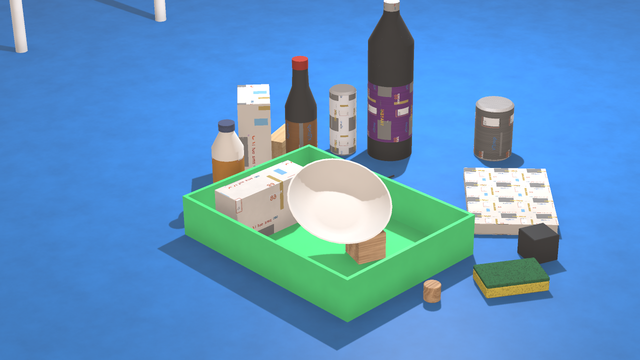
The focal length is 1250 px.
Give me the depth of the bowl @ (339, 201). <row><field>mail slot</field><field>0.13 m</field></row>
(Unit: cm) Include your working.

Actual size ≈ 17.5 cm
Edge pixels: (289, 184), (389, 217)
Size in pixels = √((389 − 289)² + (217 − 184)²) = 105 px
Depth = focal length × actual size ÷ size in pixels = 1250 × 17.5 ÷ 105 = 208.3 cm
